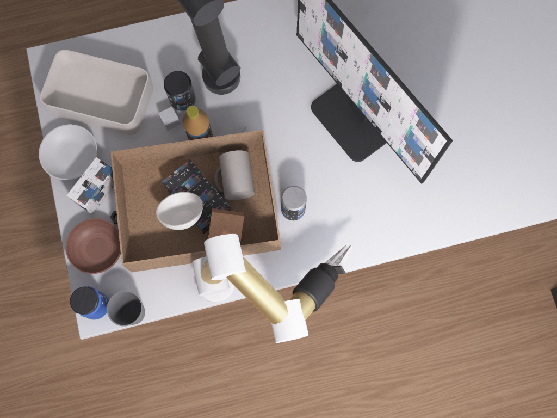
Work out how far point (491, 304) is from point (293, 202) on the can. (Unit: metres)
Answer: 1.11 m
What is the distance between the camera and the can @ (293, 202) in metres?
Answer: 1.83 m
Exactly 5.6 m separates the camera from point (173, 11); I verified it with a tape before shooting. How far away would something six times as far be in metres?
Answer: 33.6 m
